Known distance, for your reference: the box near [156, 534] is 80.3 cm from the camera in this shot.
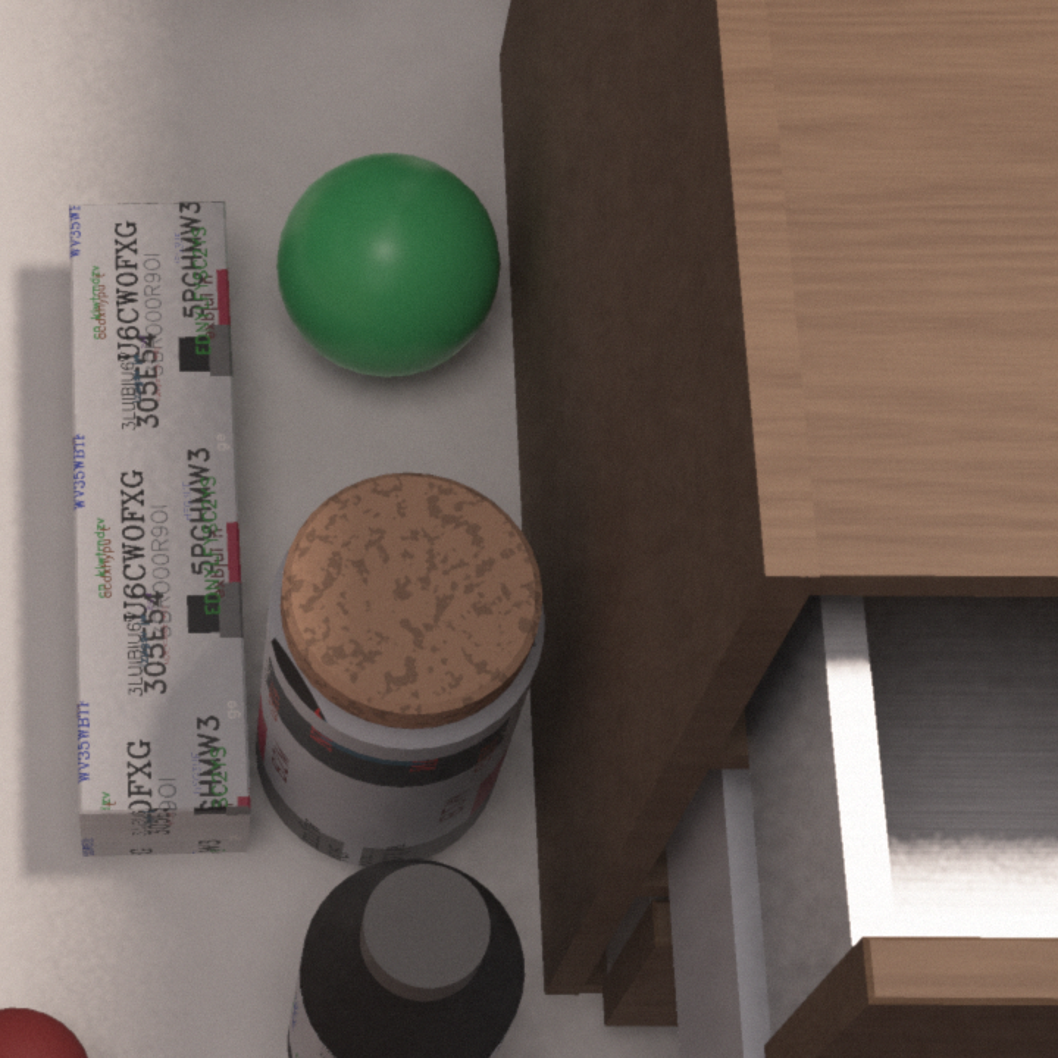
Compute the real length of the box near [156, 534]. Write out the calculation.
Depth ≈ 80.3 cm (from the question)
Opposite edges: (148, 202), (166, 853)
Size in pixels = √((166 − 148)² + (853 − 202)²) = 651 px
Focal length ≈ 2780 px
Physical size = depth × size in pixels / focal length = 80.3 × 651 / 2780 = 18.8 cm
